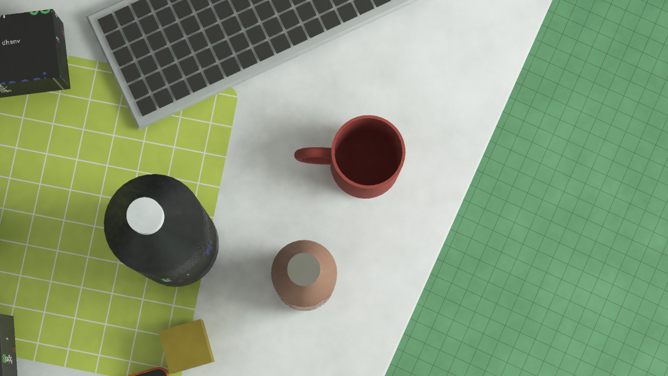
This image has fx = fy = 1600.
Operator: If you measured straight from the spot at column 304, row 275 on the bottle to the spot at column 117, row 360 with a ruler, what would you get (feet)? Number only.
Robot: 0.9
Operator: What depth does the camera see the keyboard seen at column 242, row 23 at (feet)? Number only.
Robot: 5.4
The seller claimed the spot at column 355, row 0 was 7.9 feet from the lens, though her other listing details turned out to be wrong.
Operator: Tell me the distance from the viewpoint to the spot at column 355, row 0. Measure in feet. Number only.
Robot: 5.4
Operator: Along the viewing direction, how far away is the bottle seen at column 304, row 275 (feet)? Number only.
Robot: 4.8
